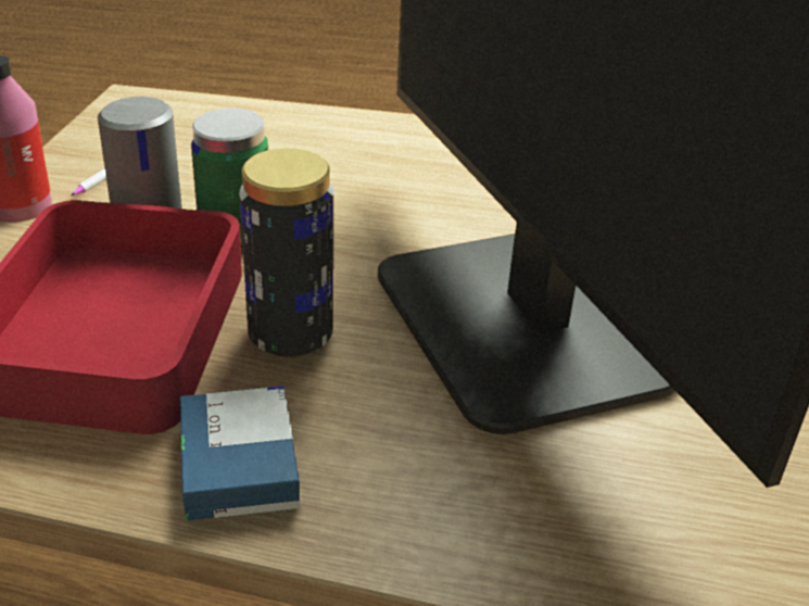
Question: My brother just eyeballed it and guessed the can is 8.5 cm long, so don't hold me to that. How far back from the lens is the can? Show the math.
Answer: True span ≈ 9.7 cm
Endpoints: (133, 96), (144, 204)
Span in pixels = √((144 − 133)² + (204 − 96)²) = 109 px
Focal length ≈ 910 px
Distance = focal length × true span / span in pixels = 910 × 9.7 / 109 = 81.0 cm
